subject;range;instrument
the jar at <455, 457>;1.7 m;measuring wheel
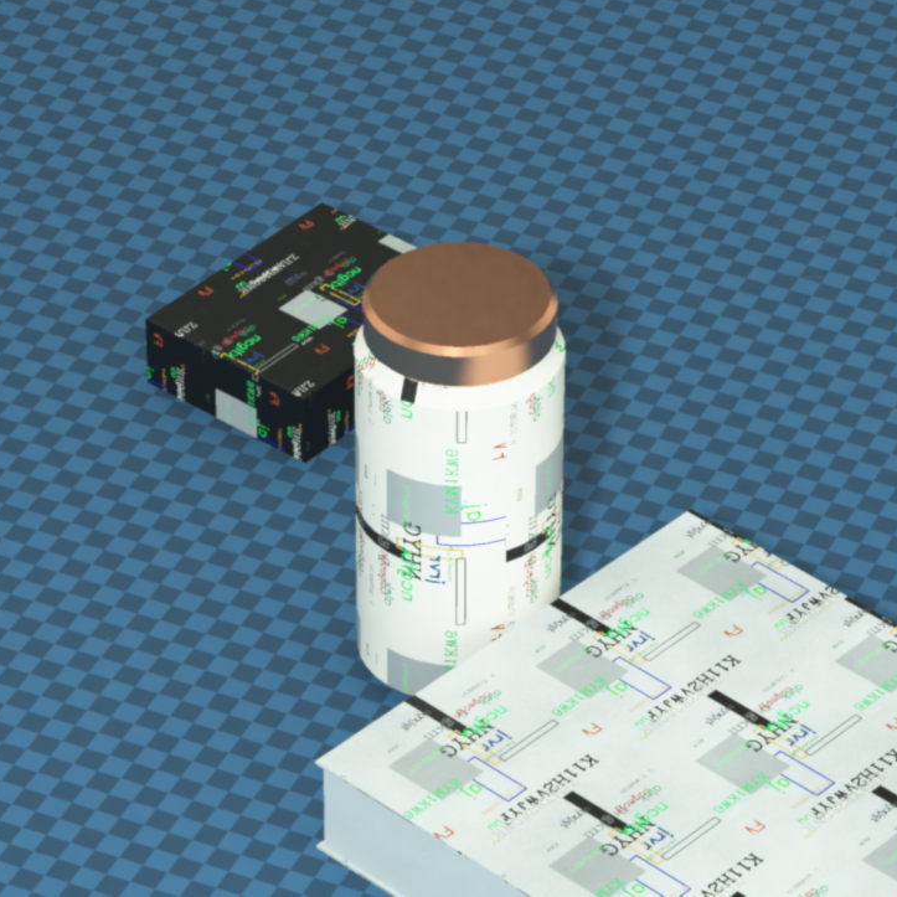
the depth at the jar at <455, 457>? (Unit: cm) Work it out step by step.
Depth ≈ 170.0 cm, as given
No estimate is needed, so the answer is 170.0 cm.
